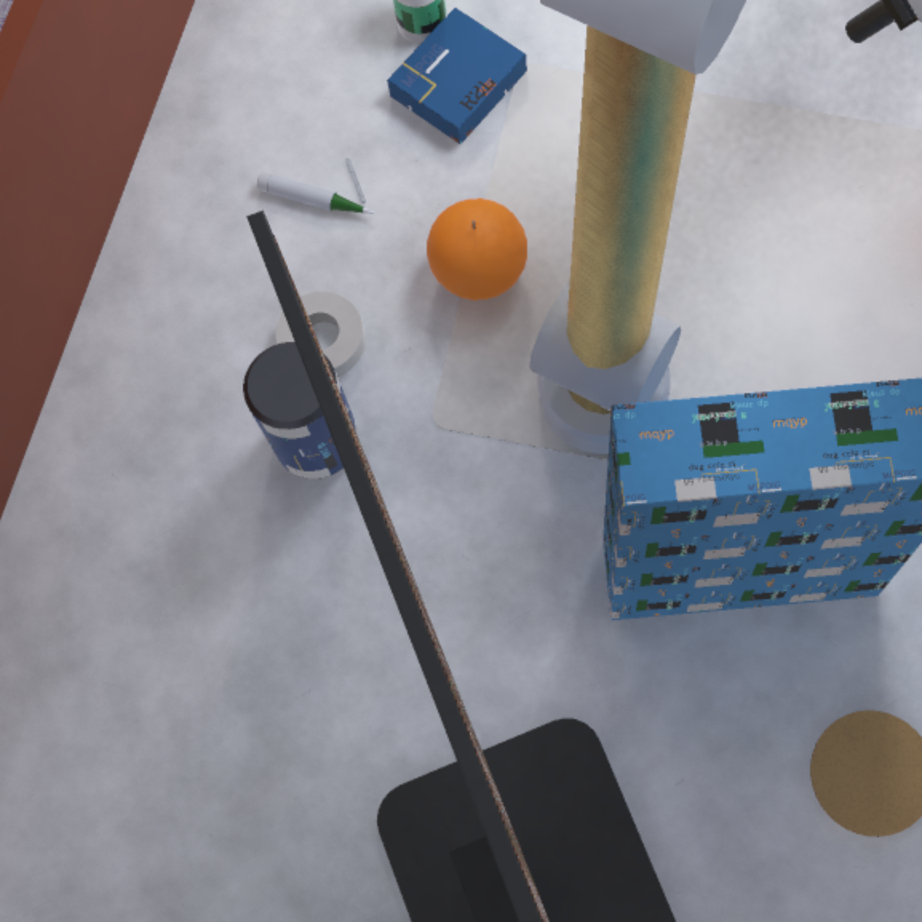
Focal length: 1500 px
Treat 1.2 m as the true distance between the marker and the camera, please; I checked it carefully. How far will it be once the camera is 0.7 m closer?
0.5 m
